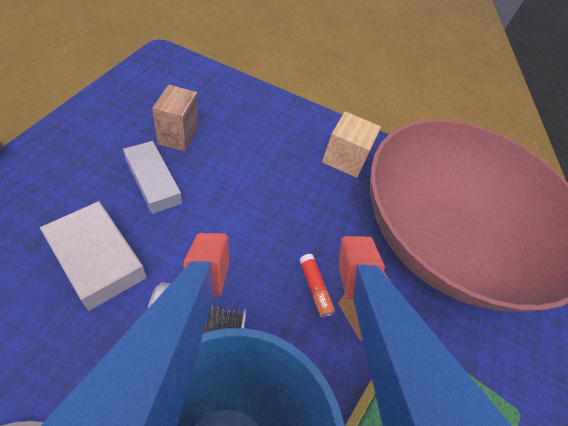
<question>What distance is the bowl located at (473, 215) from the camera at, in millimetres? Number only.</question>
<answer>327</answer>
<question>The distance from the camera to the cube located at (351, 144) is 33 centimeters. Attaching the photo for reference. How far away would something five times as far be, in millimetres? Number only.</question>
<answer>1650</answer>
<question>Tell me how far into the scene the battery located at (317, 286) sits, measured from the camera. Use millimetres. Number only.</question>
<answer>273</answer>
